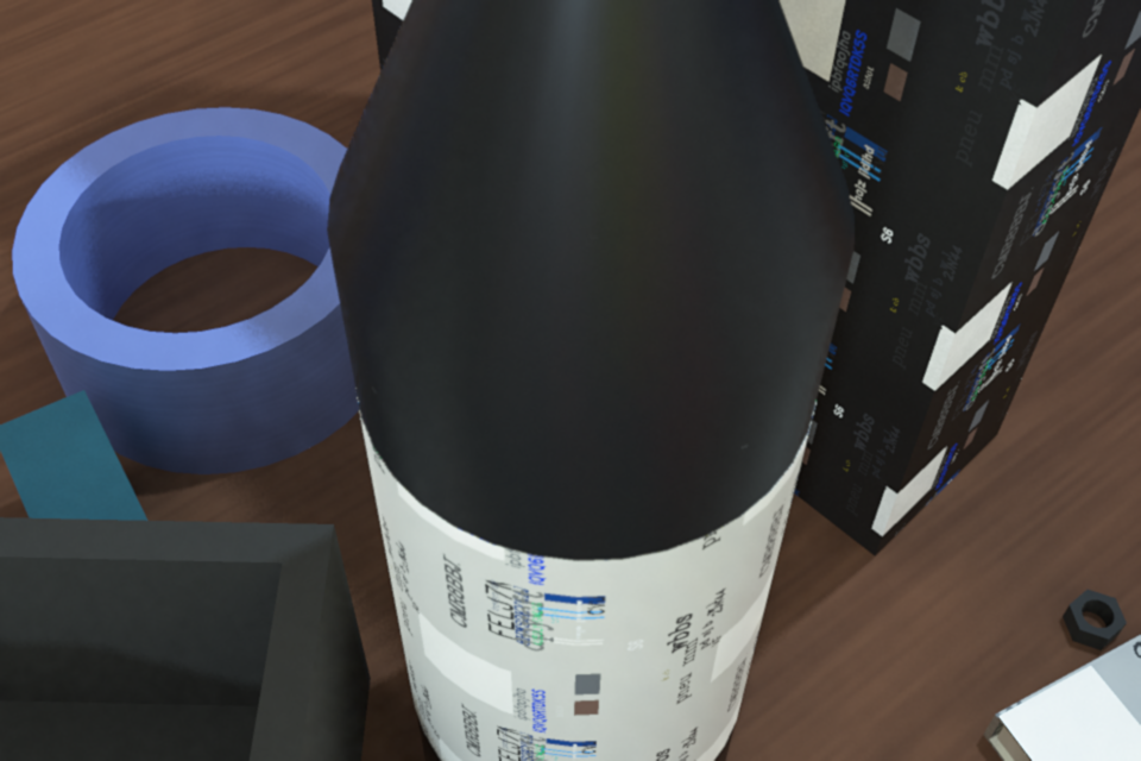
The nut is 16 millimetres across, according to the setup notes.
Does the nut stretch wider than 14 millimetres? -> yes
